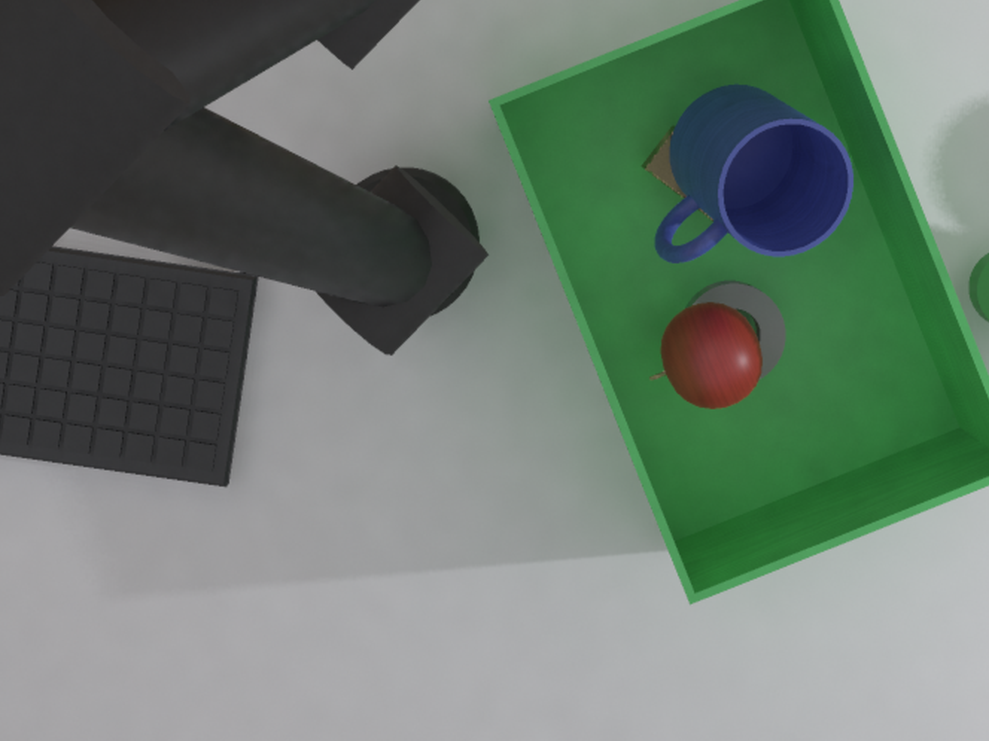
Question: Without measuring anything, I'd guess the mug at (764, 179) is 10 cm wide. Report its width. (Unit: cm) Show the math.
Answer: Depth ≈ 102.3 cm
Edge pixels: (671, 167), (851, 197)
Size in the image = sqrt((851 - 671)^2 + (197 - 167)^2) = 182 px
Focal length ≈ 1800 px
Physical size = depth * size in the image / focal length = 102.3 * 182 / 1800 = 10.3 cm
